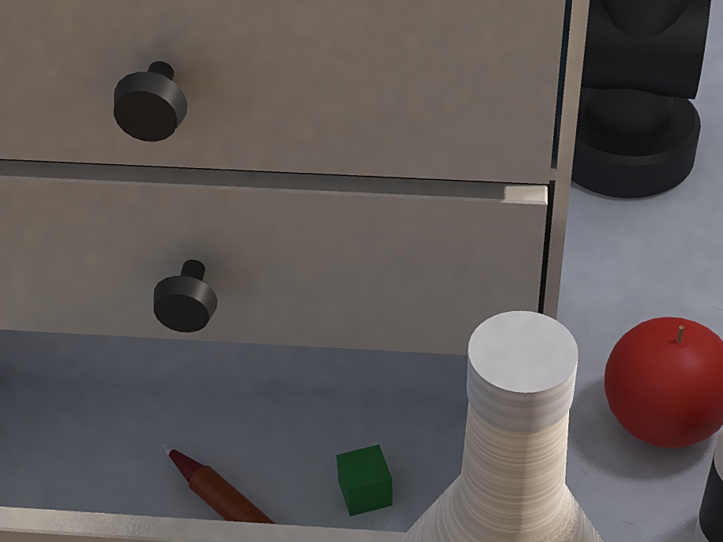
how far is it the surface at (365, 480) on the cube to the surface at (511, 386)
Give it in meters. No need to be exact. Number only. 0.32
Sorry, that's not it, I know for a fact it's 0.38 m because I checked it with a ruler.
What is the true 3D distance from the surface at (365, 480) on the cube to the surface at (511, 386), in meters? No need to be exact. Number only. 0.38
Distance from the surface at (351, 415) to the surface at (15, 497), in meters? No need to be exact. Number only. 0.21
